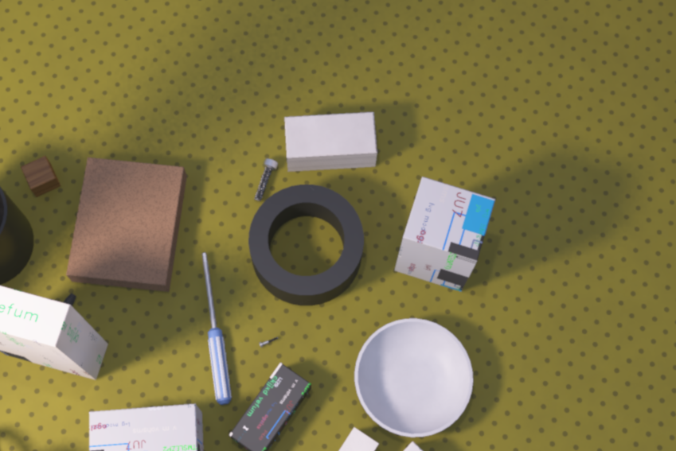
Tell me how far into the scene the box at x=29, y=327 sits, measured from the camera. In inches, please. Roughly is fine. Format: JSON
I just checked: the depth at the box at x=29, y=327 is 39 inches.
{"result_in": 39}
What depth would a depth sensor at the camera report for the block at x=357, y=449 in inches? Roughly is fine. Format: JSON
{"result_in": 44}
